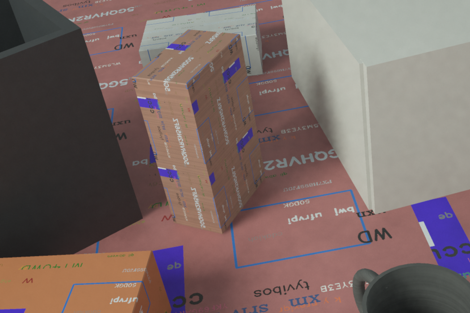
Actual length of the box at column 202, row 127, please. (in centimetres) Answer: about 19.8 centimeters
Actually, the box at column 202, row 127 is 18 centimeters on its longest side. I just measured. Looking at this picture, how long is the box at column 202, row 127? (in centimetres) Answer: 18 centimeters
